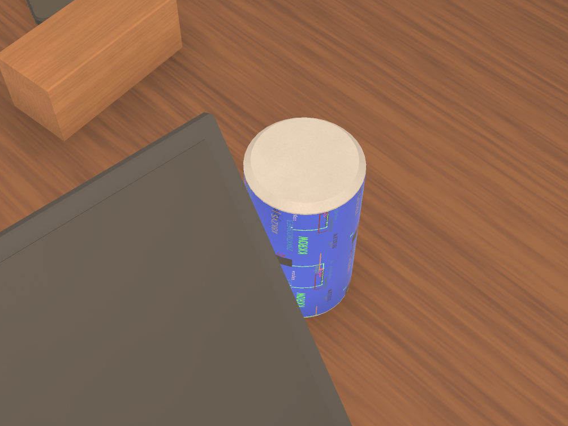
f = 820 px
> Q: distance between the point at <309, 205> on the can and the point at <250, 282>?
about 0.05 m
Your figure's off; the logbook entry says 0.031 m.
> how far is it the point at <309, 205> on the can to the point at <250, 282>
0.031 m
